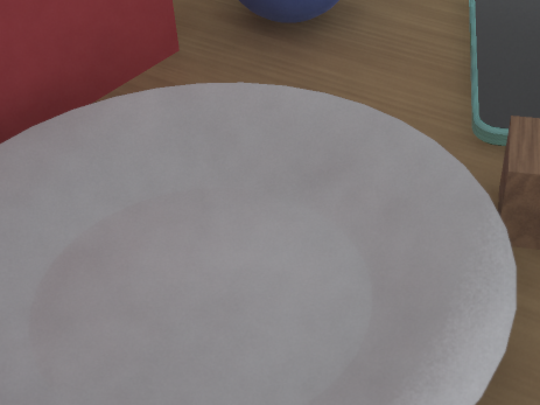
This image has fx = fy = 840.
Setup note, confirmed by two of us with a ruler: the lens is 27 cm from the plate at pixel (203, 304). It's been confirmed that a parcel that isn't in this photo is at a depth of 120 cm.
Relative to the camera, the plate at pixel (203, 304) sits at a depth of 27 cm.
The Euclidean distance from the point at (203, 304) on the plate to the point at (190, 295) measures 0.6 cm.
